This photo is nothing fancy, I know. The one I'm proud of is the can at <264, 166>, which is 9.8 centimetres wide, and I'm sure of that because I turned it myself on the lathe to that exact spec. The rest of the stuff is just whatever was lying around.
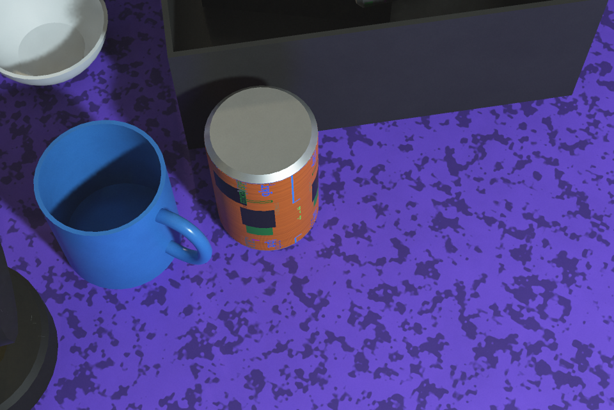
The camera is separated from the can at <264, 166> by 90.3 centimetres.
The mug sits 105.5 centimetres from the camera.
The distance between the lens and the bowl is 114.5 centimetres.
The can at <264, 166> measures 9.8 centimetres across.
